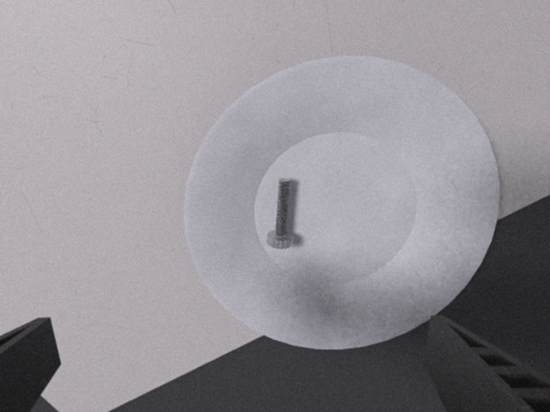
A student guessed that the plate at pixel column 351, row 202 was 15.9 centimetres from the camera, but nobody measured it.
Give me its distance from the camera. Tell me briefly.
About 18.9 centimetres.

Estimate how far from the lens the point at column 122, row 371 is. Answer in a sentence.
The camera is 23.4 centimetres from the point at column 122, row 371.

